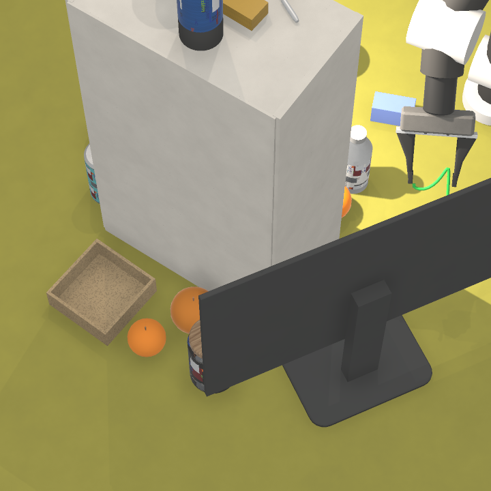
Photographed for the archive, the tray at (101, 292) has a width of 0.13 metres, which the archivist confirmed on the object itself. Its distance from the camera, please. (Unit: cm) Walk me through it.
Physical span ~ 13.0 cm (your figure)
Opposite edges: (72, 265), (132, 318)
Span in the image = sqrt((132 - 72)**2 + (318 - 265)**2) = 80 px
Focal length ~ 1480 px
Depth = focal length * physical span / span in the image = 1480 * 13.0 / 80 = 240.5 cm
